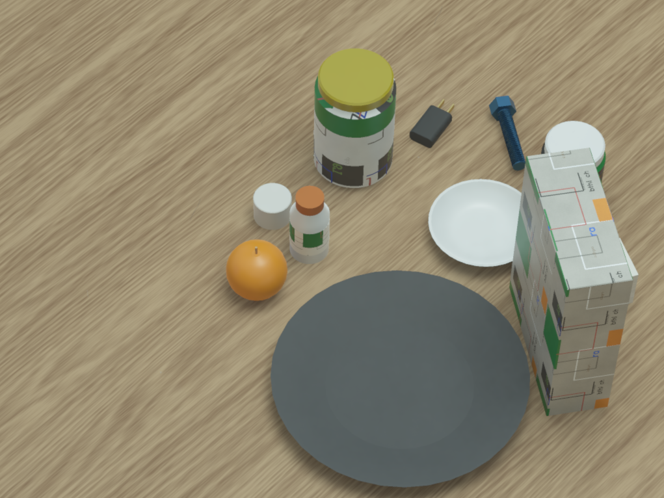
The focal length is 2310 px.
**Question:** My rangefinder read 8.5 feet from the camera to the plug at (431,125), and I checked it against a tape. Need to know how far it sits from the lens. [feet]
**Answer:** 8.5 feet.

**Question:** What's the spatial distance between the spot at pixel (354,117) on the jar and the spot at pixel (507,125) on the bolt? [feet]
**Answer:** Roughly 0.7 feet.

